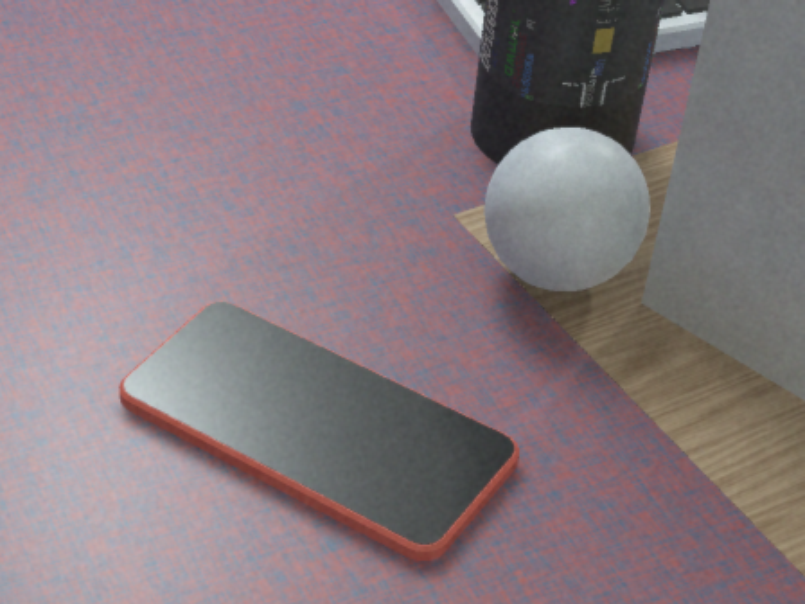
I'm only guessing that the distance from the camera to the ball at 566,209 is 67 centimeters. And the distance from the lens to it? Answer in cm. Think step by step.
Real size ≈ 6.5 cm
Edges: (484, 209), (649, 209)
Size in pixels = 649 − 484 = 165 px
Focal length ≈ 1740 px
Depth = focal length × real size ÷ size in pixels = 1740 × 6.5 ÷ 165 = 68.5 cm
